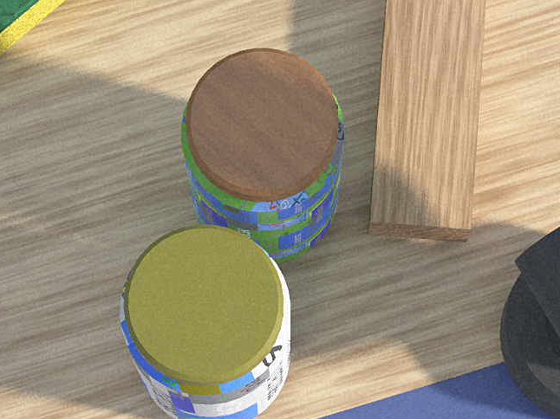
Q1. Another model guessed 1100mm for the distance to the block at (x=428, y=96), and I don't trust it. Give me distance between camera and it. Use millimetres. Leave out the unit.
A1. 1037

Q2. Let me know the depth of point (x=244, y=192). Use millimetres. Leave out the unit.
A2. 917

